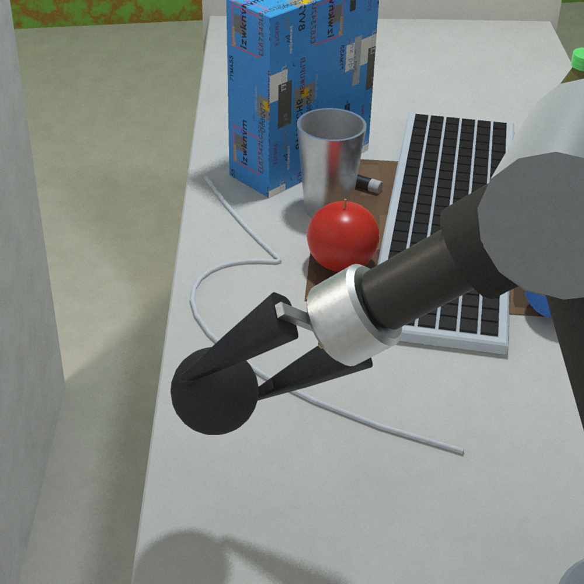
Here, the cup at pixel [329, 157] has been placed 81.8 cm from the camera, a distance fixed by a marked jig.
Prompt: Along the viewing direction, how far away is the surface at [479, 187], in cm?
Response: 88.6 cm

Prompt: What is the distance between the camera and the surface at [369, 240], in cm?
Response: 78 cm

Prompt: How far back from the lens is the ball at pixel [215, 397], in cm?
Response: 54.9 cm

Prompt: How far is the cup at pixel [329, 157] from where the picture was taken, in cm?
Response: 81.8 cm

